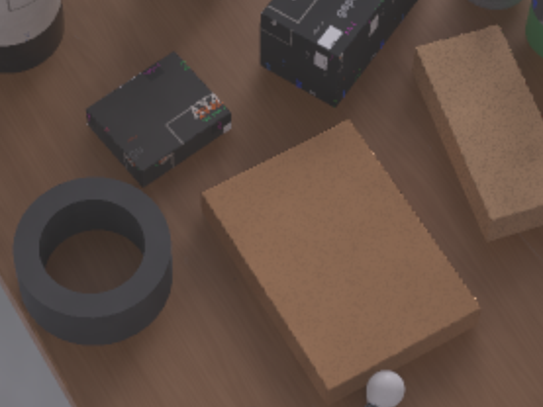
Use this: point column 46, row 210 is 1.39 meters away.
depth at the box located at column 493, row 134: 1.44 meters.
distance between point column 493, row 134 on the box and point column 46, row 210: 0.32 meters.
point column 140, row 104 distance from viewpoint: 1.46 meters.
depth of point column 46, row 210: 1.39 meters.
